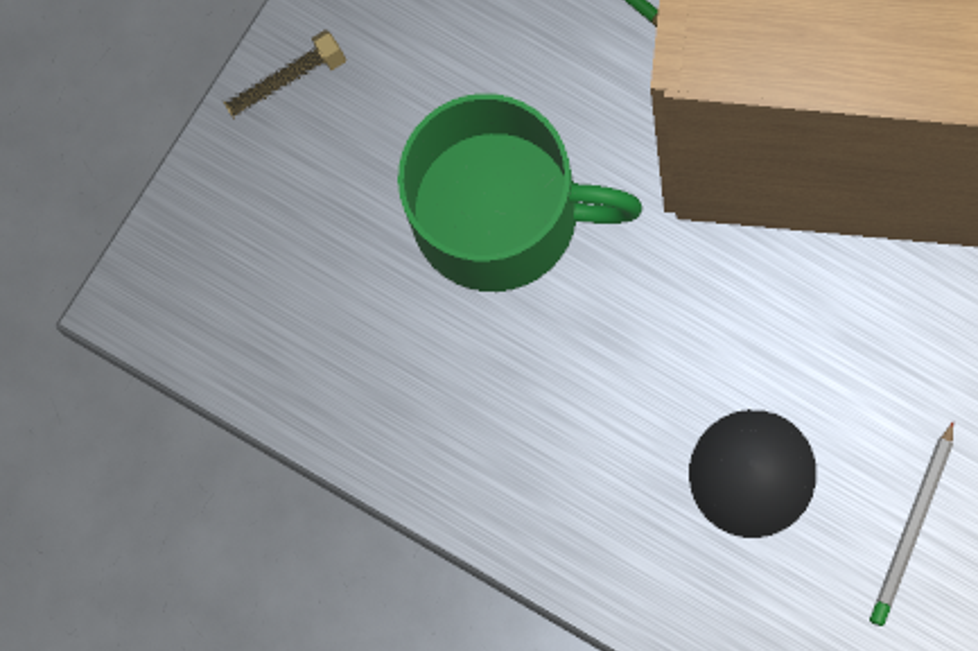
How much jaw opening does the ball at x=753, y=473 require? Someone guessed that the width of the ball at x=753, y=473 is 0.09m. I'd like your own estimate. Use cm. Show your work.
Distance ≈ 210.7 cm
Edges: (690, 473), (814, 473)
Size in pixels = 814 − 690 = 124 px
Focal length ≈ 4090 px
True size = distance × size in pixels ÷ focal length = 210.7 × 124 ÷ 4090 = 6.4 cm
